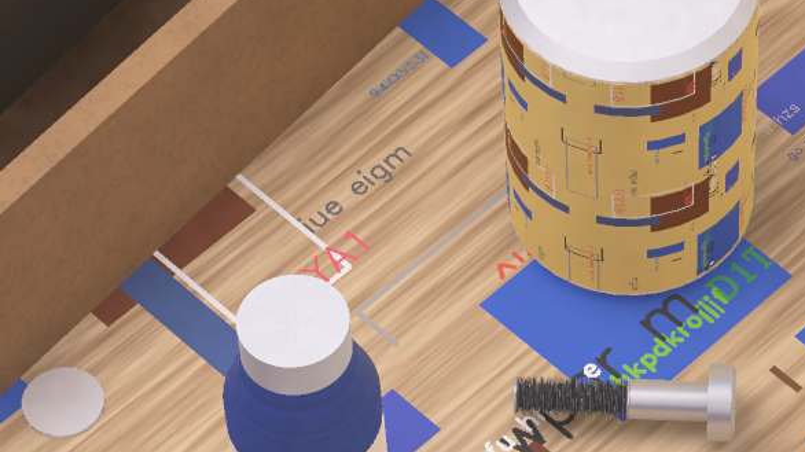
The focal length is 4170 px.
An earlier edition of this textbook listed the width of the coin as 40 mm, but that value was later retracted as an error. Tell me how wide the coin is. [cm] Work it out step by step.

Distance from the camera ≈ 121.5 cm
Opposite edges: (21, 403), (103, 403)
Span in the image = 103 - 21 = 82 px
Real span = distance from the camera × span in the image / focal length = 121.5 × 82 / 4170 = 2.4 cm
